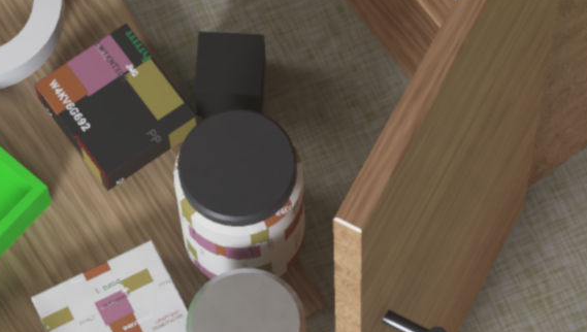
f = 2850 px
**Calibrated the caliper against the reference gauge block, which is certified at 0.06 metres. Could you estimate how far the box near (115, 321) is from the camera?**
Roughly 1.83 metres

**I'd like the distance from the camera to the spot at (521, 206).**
Roughly 1.87 metres

